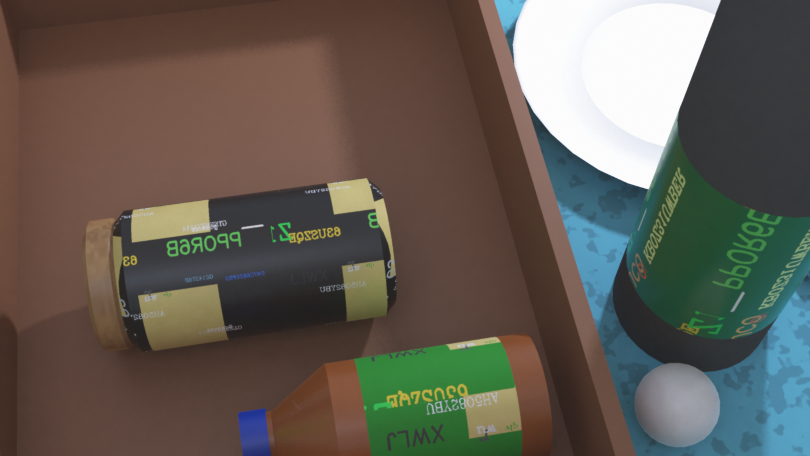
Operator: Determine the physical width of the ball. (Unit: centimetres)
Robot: ~4.1 cm
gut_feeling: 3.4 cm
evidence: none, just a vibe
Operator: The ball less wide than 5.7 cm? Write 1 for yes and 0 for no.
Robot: 1
